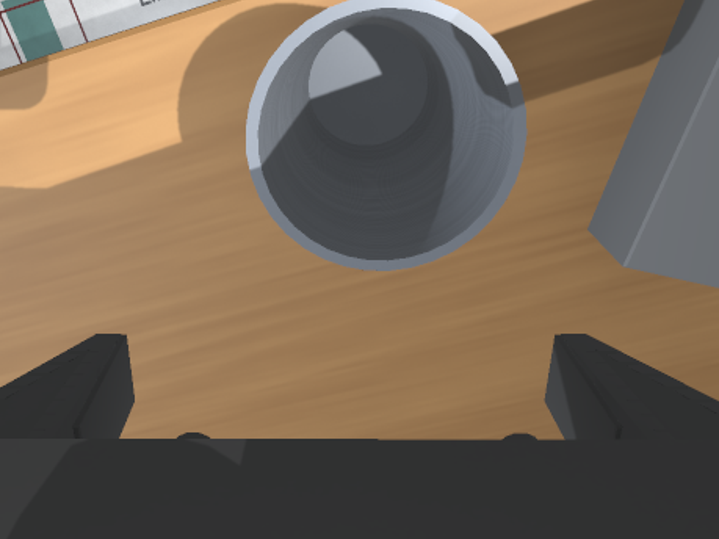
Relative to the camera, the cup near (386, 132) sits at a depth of 24.8 cm.
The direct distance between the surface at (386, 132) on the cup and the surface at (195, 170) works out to 7.2 cm.
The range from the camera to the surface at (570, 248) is 27.4 cm.
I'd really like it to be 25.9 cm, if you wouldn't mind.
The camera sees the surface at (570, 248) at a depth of 27.4 cm.
